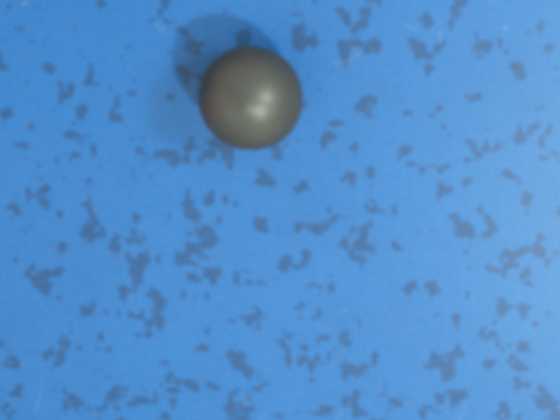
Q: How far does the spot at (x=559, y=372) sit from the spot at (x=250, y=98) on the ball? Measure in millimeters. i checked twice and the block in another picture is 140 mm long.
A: 198 mm
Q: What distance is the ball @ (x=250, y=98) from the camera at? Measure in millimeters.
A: 366 mm
